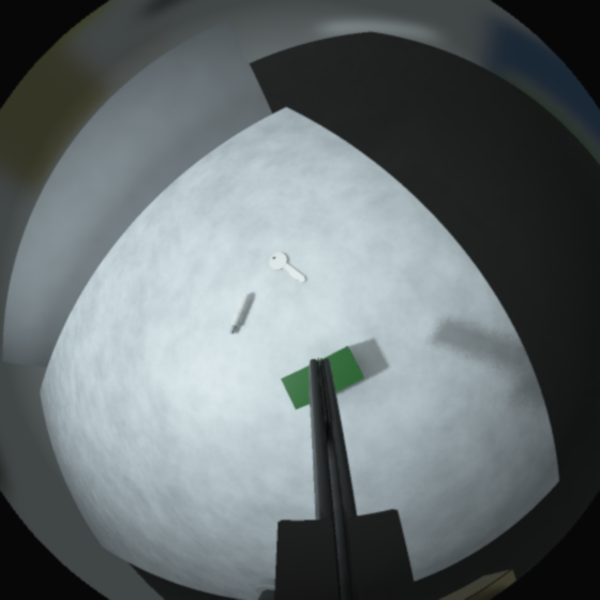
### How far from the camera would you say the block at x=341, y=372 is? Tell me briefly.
Somewhere near 187 mm.

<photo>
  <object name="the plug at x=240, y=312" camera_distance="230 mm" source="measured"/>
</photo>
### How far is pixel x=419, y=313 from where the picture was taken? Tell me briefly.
That's 192 mm.

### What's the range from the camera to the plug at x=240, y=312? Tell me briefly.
230 mm, as you mentioned.

